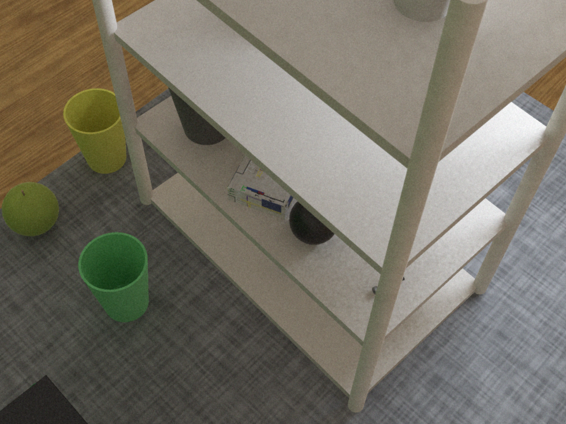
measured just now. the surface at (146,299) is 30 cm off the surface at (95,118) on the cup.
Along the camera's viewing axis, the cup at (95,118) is 116 cm out.
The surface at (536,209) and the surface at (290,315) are 40 cm apart.
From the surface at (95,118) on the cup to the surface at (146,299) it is 30 cm.
